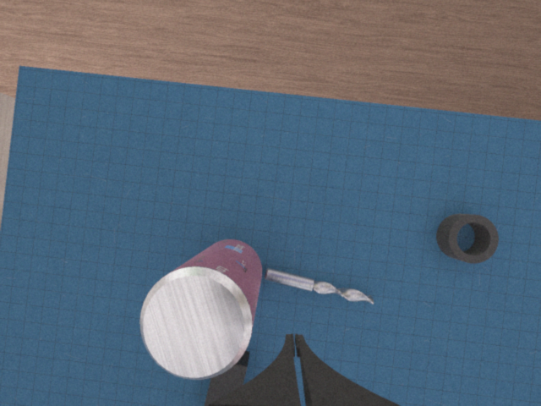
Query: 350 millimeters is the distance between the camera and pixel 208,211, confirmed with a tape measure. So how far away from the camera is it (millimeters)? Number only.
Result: 350
